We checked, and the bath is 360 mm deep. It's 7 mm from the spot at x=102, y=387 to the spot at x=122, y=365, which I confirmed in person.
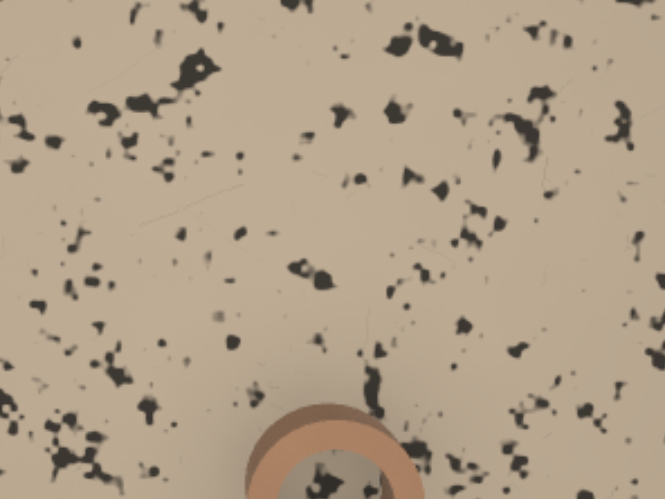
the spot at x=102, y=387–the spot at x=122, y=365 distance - 7 mm
